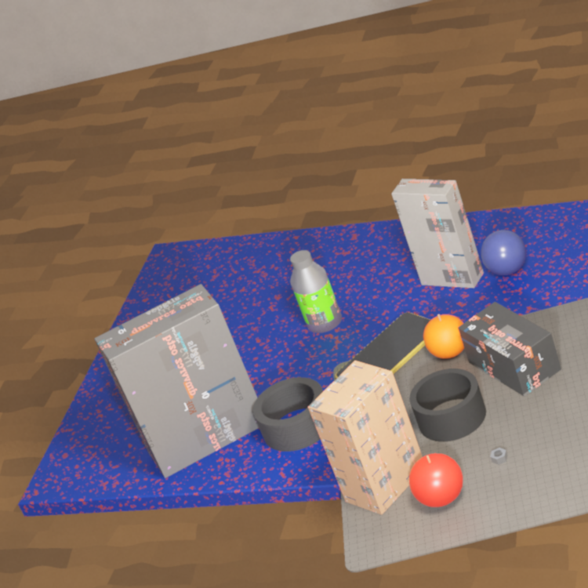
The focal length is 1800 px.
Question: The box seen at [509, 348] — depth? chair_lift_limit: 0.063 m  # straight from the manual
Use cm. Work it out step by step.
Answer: True size ≈ 14.3 cm
Opposite edges: (466, 321), (553, 374)
Size in pixels = √((553 − 466)² + (374 − 321)²) = 102 px
Distance = focal length × true size ÷ size in pixels = 1800 × 14.3 ÷ 102 = 252.4 cm
